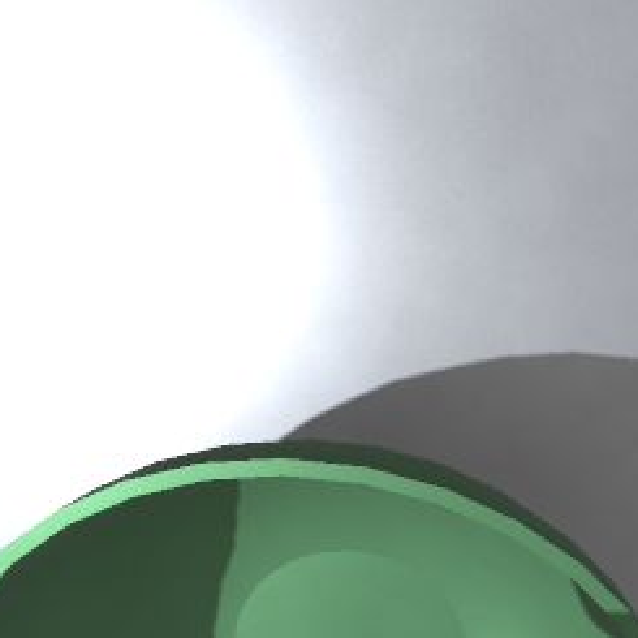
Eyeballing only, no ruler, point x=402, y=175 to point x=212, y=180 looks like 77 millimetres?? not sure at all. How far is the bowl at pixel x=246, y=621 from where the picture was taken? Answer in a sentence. Its depth is about 203 millimetres.
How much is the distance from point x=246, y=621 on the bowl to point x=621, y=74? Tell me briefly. approx 155 millimetres
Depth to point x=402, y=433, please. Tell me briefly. 189 millimetres, roughly.
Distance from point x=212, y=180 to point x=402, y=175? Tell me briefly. Around 40 millimetres.
